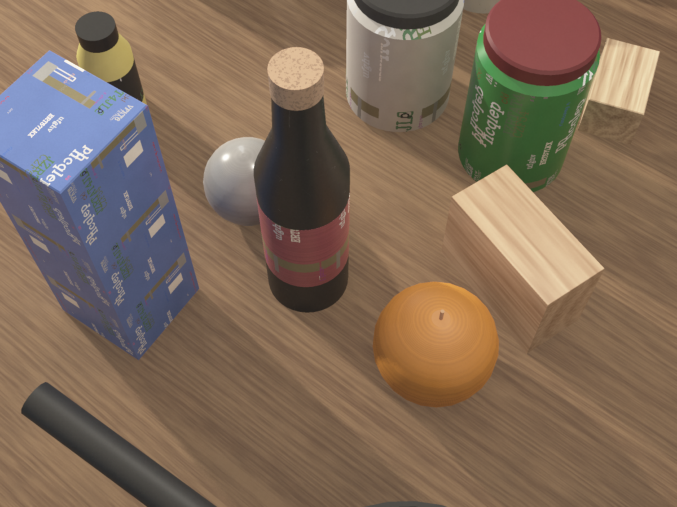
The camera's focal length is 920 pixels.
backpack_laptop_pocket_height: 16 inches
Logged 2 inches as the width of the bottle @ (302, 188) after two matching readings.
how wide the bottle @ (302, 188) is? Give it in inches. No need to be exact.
2 inches.
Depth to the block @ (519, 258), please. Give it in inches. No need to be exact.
~21 inches.
